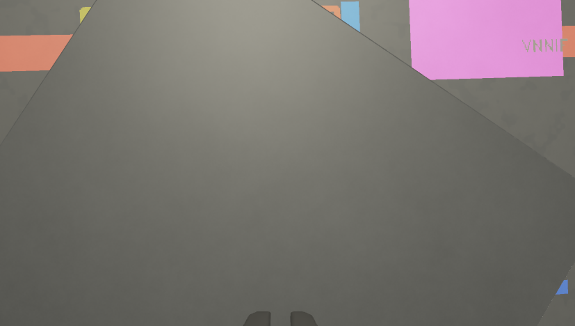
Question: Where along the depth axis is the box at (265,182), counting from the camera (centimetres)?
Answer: 15.6

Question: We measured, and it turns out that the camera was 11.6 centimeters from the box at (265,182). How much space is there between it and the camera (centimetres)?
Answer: 11.6

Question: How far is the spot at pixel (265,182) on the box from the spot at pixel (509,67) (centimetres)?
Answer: 11.2

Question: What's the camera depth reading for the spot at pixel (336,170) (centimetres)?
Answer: 11.8

